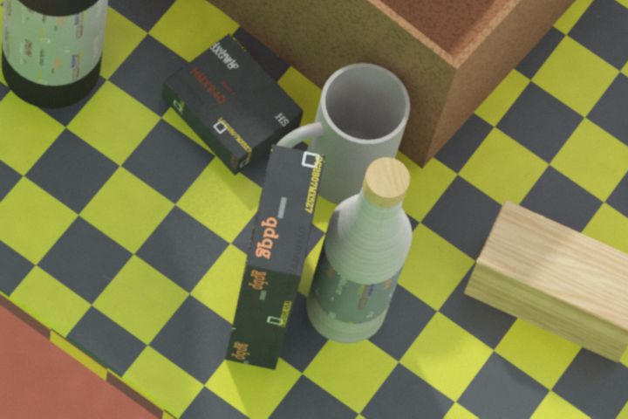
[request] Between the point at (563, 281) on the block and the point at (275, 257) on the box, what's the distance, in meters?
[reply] About 0.26 meters
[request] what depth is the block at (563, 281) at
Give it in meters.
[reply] About 2.12 meters
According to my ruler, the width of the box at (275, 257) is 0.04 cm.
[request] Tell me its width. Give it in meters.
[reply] I think there's been a mix-up: it looks like 0.04 meters, not 0.04 cm.
